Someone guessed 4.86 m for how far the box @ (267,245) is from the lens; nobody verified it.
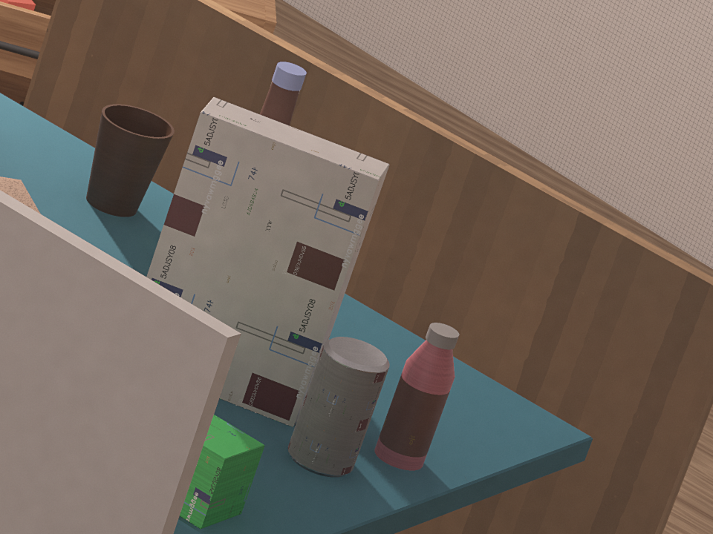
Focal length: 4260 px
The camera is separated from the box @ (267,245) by 4.1 m.
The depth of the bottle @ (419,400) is 4.12 m.
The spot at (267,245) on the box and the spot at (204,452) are 0.3 m apart.
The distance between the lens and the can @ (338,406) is 4.04 m.
